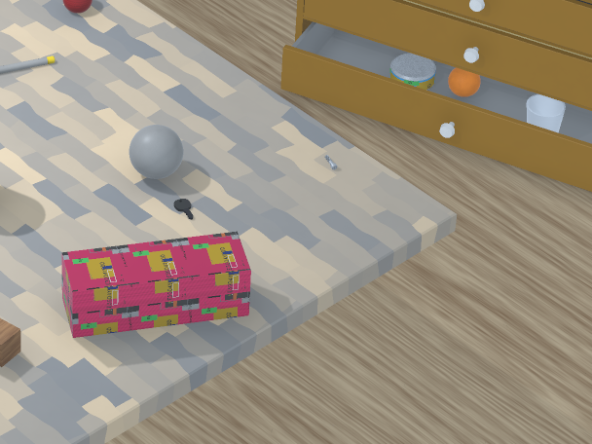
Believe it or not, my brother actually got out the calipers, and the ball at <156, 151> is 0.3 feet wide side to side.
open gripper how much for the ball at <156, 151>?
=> From what you told me, 0.3 feet.
